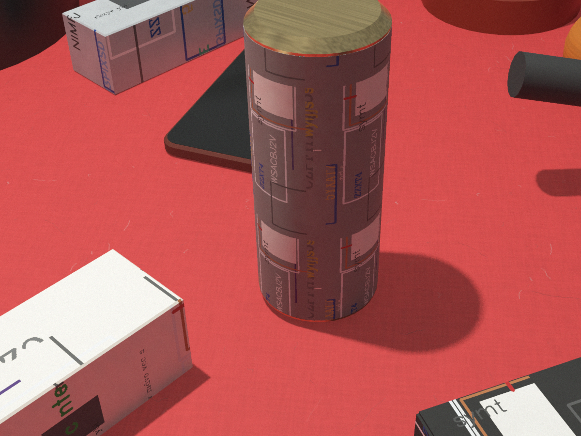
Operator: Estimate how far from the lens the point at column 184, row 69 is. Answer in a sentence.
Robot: I'd estimate 54.8 cm.
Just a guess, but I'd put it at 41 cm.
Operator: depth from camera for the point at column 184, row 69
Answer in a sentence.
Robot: The point at column 184, row 69 sits about 54.8 cm away.
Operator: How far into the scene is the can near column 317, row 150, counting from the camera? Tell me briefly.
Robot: 31 cm, roughly.
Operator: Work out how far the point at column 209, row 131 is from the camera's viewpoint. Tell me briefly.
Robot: Somewhere near 47.6 cm.
